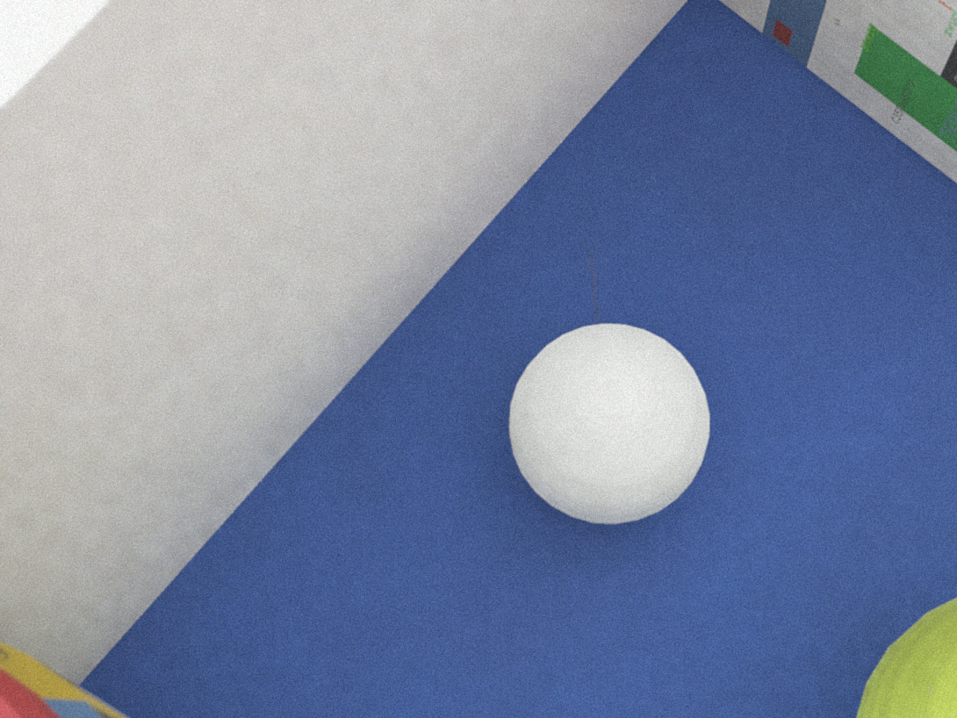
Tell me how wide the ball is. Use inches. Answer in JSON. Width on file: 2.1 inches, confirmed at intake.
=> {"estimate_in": 2.1}
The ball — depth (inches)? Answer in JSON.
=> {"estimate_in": 17.2}
